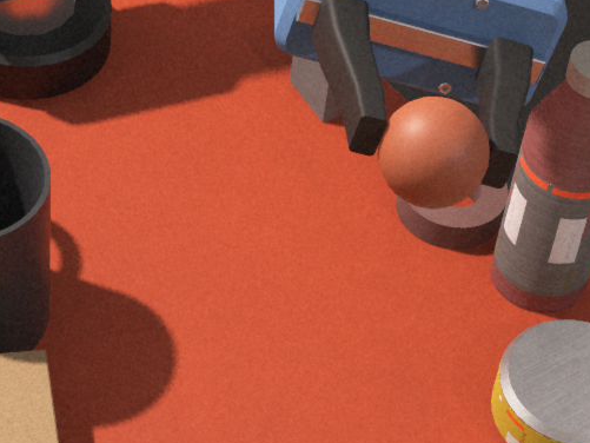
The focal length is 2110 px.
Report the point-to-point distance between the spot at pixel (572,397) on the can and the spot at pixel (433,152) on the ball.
roughly 40.1 cm
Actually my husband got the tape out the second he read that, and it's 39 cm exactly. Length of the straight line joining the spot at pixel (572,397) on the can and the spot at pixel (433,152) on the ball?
39 cm
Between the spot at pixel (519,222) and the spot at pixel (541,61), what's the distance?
roughly 33.2 cm
